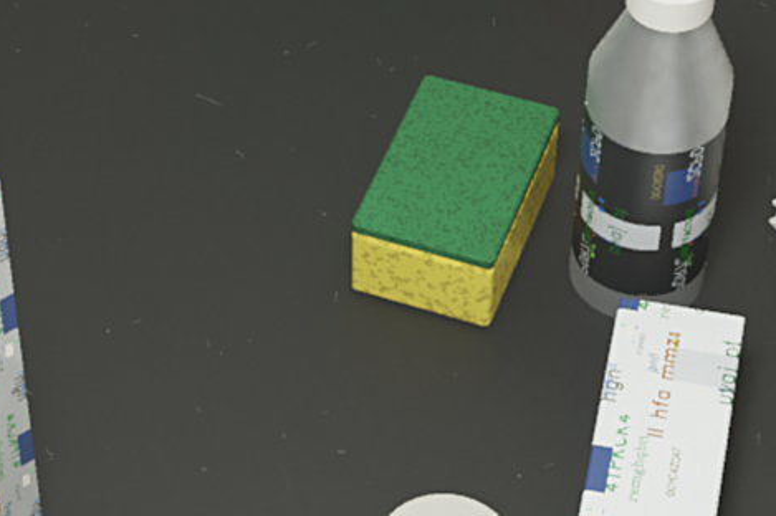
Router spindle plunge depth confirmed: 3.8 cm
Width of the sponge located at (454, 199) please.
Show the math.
Distance from the camera ≈ 104.2 cm
Opposite edges: (380, 165), (530, 231)
Apparent size = √((530 - 380)² + (231 - 165)²) = 164 px
Focal length ≈ 2710 px
Physical size = distance from the camera × apparent size / focal length = 104.2 × 164 / 2710 = 6.3 cm
